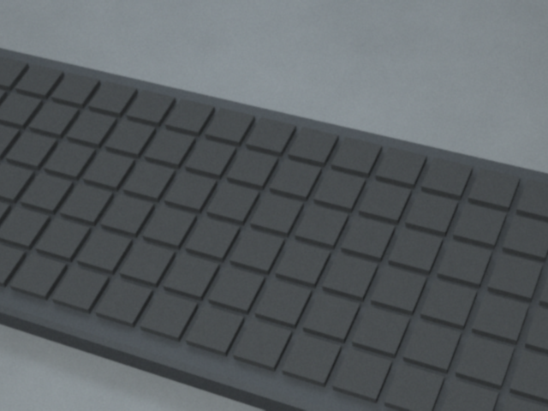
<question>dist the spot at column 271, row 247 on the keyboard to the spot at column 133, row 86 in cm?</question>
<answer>approx. 11.6 centimeters</answer>
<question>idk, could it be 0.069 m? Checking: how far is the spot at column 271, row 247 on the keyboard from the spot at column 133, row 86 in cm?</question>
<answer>approx. 11.6 centimeters</answer>
